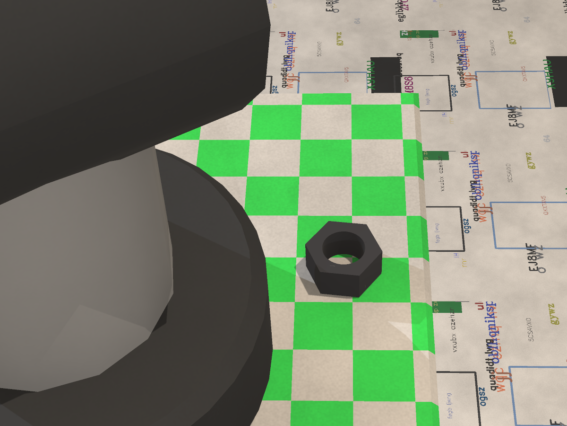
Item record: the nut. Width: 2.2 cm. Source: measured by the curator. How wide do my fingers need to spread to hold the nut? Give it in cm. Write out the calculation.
Real size ~ 2.2 cm (from the question)
Answer: 2.2 cm
